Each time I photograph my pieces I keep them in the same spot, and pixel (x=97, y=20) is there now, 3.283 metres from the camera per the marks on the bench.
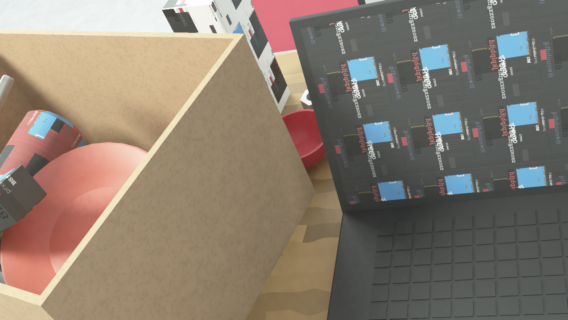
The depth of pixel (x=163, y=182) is 0.59 metres.
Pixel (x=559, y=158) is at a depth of 0.66 metres.
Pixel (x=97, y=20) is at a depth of 3.283 metres.
